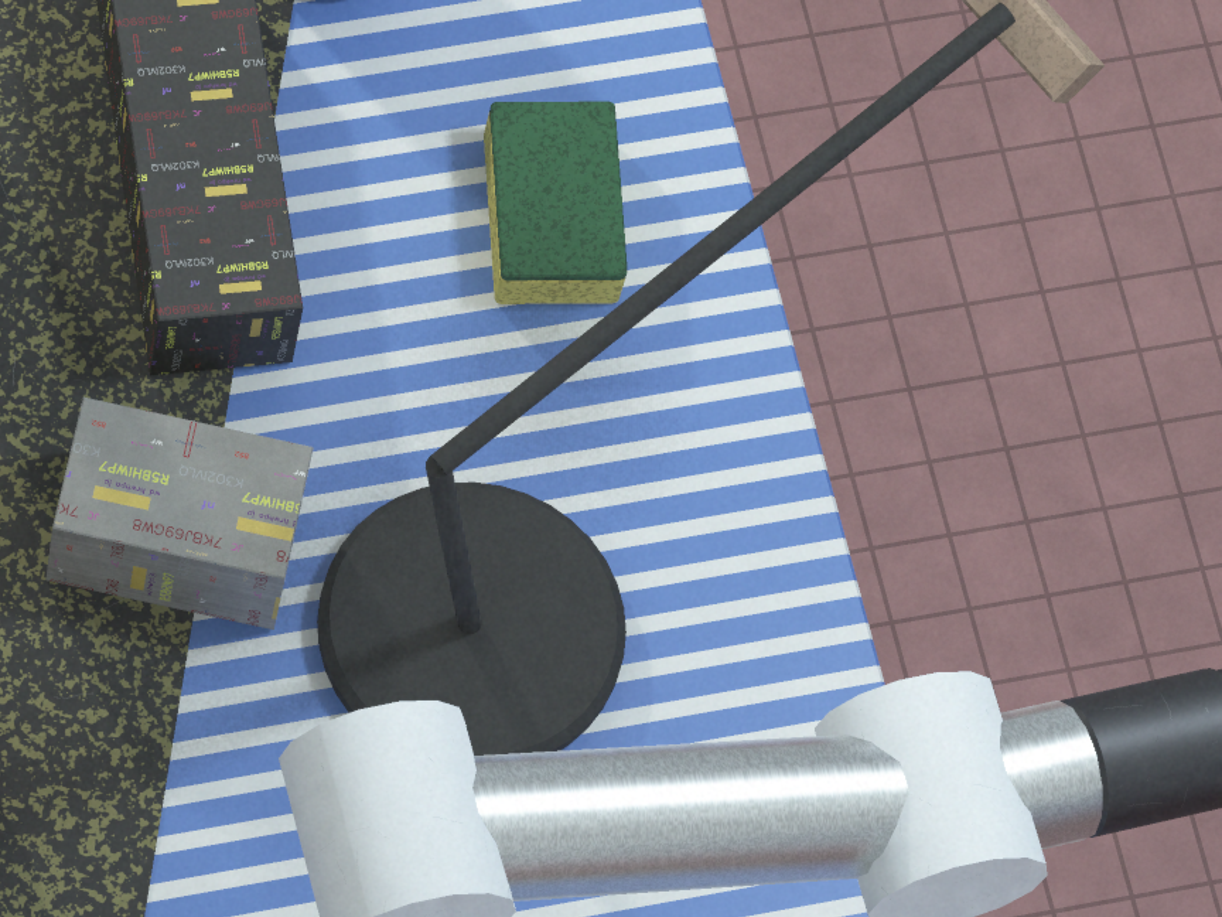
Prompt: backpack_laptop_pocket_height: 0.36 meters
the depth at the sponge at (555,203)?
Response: Relative to the camera, the sponge at (555,203) sits at a depth of 3.24 meters.

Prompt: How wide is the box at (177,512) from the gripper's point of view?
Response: The span of the box at (177,512) from edge to edge is 0.12 meters.

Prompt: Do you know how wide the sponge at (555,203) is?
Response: The true width of the sponge at (555,203) is 0.07 meters.

